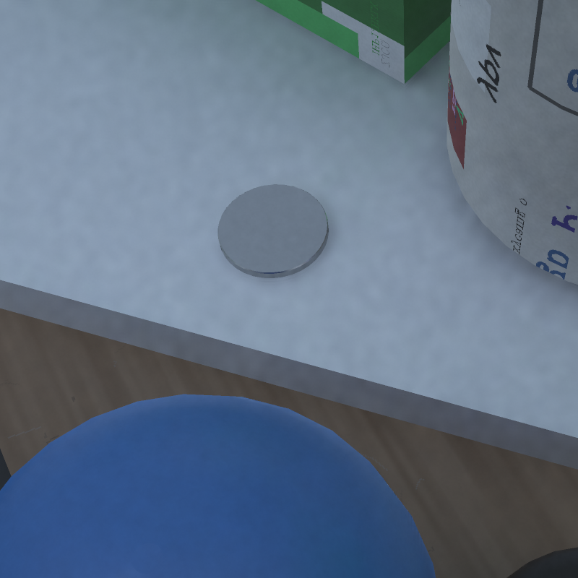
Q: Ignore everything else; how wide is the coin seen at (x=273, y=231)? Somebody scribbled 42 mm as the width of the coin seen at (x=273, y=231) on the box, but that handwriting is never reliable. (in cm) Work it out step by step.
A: Depth ≈ 22.6 cm
Edge pixels: (219, 244), (327, 217)
Size in the image = √((327 − 219)² + (244 − 217)²) = 111 px
Focal length ≈ 1080 px
Actual size = depth × size in the image / focal length = 22.6 × 111 / 1080 = 2.3 cm
